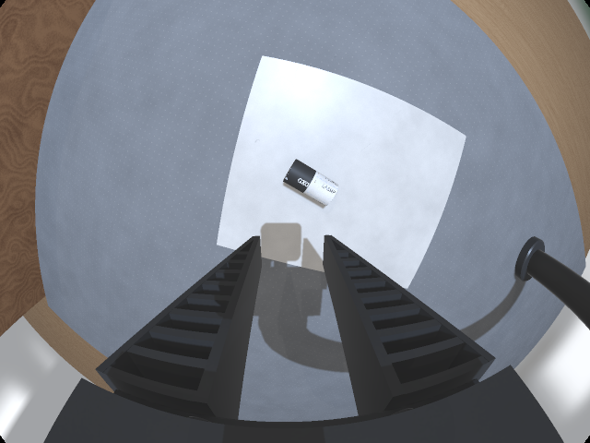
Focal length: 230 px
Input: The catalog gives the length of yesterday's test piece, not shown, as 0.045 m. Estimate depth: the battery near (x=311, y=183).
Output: 0.211 m
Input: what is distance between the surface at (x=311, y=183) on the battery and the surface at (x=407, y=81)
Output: 0.166 m
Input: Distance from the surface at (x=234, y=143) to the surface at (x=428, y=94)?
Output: 0.229 m
